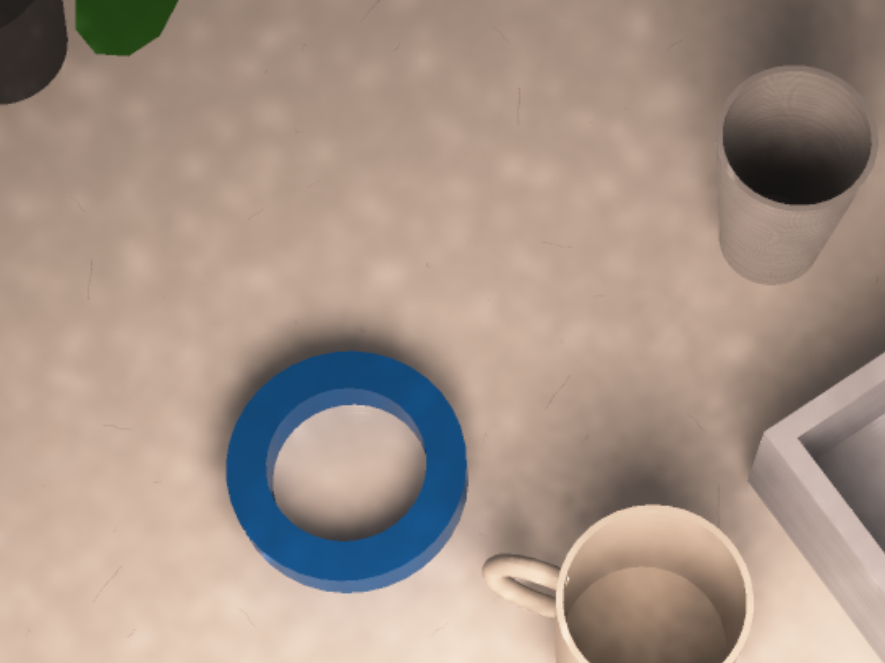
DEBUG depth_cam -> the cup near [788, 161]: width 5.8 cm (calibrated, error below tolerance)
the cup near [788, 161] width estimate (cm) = 5.8
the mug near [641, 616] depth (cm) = 73.7
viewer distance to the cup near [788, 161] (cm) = 76.9
